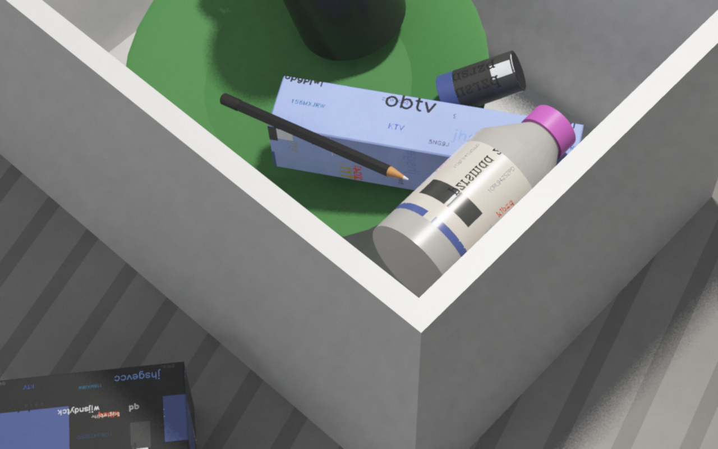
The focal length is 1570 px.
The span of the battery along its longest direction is 5.3 cm.
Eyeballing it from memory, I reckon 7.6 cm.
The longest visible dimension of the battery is 5.3 cm.
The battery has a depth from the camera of 95.8 cm.
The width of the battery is 2.5 cm.
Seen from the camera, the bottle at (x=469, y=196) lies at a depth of 84.7 cm.
